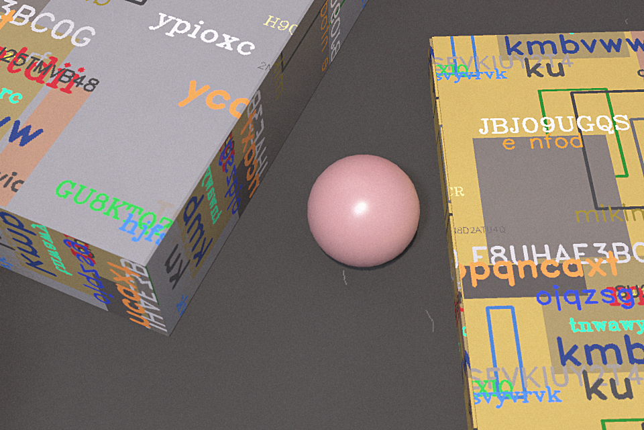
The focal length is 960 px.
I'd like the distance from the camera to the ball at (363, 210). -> 31.9 centimeters
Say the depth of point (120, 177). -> 31.1 centimeters
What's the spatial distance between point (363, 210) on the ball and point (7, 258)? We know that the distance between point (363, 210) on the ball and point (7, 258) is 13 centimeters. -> 13 centimeters
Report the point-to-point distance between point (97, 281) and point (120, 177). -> 3.7 centimeters
